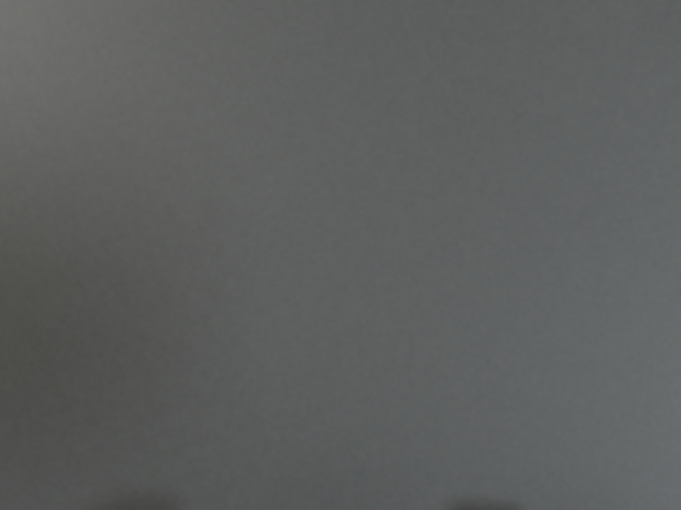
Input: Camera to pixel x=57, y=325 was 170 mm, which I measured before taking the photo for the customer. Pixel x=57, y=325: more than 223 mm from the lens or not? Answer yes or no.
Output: no
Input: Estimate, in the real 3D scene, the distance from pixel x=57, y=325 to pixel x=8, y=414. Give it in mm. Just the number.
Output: 17
